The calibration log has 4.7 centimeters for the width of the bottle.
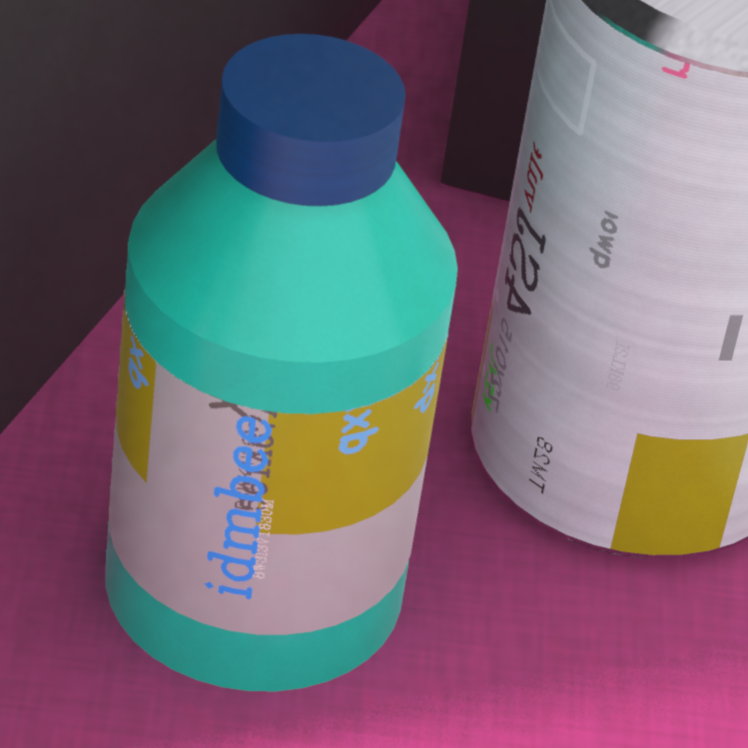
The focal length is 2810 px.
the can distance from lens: 42 centimeters
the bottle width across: 4.7 centimeters
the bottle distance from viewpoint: 39.4 centimeters
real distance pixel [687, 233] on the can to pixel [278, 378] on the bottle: 6.9 centimeters
